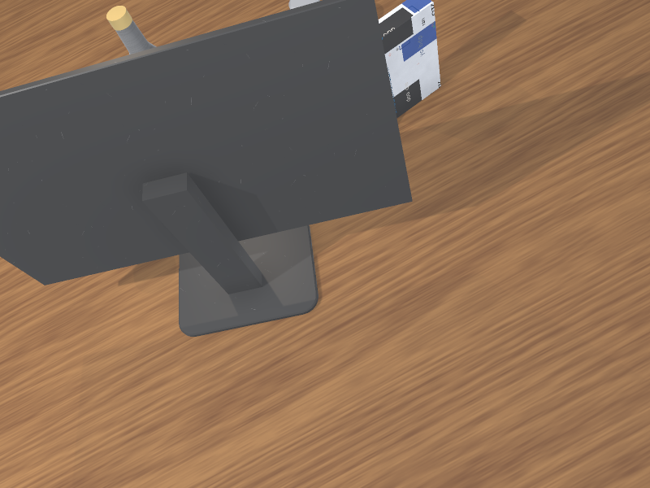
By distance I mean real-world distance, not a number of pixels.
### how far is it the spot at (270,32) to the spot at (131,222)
13.5 in

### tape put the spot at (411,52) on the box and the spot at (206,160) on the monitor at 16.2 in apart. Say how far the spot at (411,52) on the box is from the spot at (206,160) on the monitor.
16.2 in

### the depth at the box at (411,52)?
35.9 in

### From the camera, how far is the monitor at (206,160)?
26.4 in

